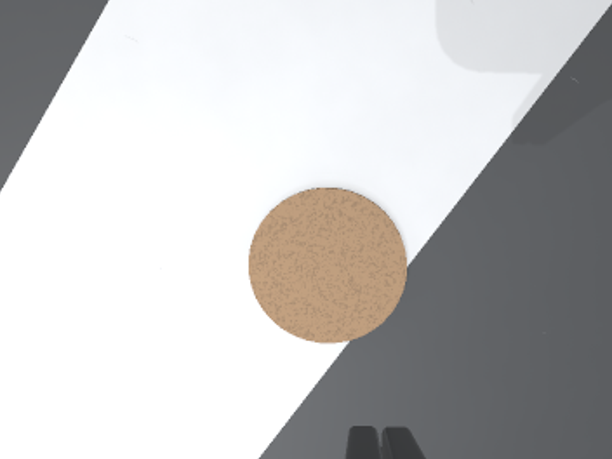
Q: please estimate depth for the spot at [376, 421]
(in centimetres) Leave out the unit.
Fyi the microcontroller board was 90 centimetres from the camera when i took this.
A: 40
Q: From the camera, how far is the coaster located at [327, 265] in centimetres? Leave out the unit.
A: 38.2
